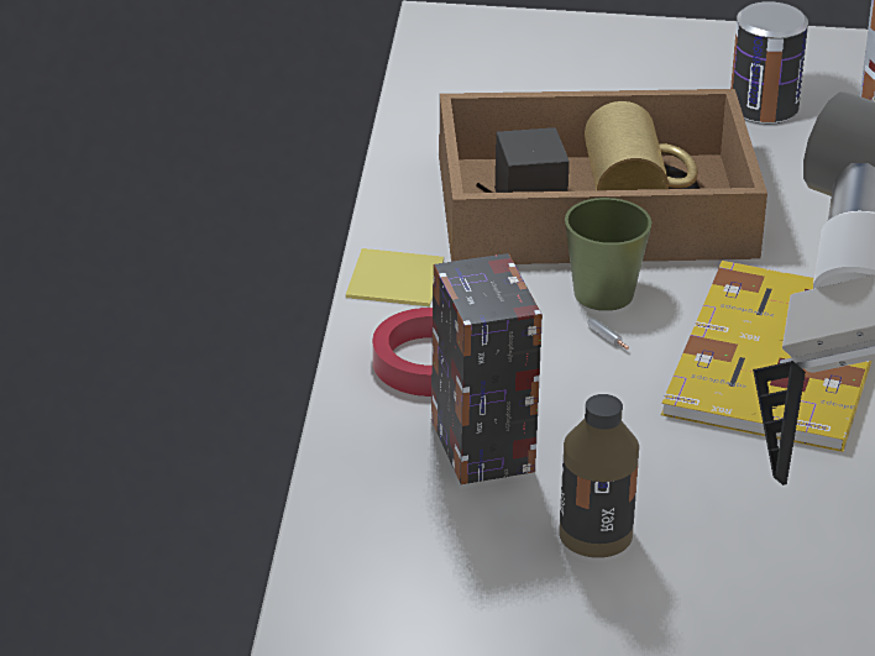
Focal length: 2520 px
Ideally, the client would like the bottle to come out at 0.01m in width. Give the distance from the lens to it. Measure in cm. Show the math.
Real size ≈ 6.0 cm
Edge pixels: (563, 474), (637, 478)
Size in pixels = √((637 - 563)² + (478 - 474)²) = 74 px
Depth = focal length × real size / size in pixels = 2520 × 6.0 / 74 = 204.3 cm
